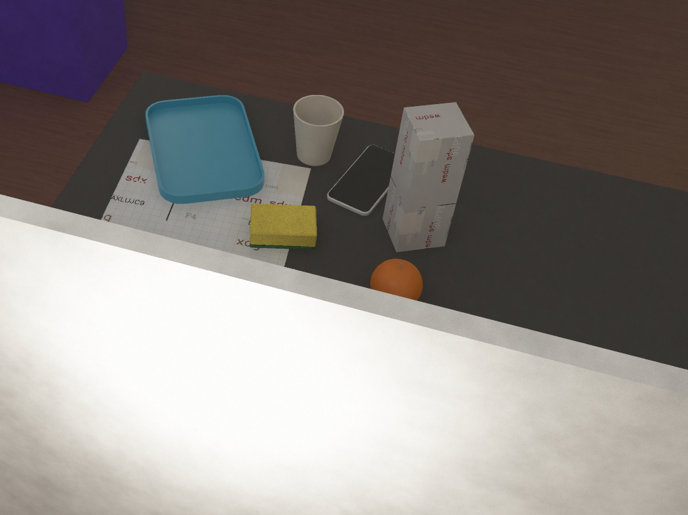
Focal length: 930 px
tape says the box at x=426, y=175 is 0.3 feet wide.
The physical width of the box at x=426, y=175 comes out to 0.3 feet.
